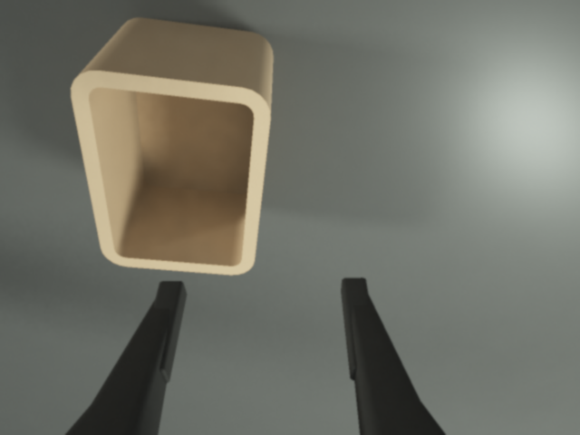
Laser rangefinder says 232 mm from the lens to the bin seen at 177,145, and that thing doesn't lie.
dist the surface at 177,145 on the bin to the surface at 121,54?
74 mm.

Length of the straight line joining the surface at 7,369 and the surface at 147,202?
248 mm.

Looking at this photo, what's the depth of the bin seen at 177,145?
232 mm.

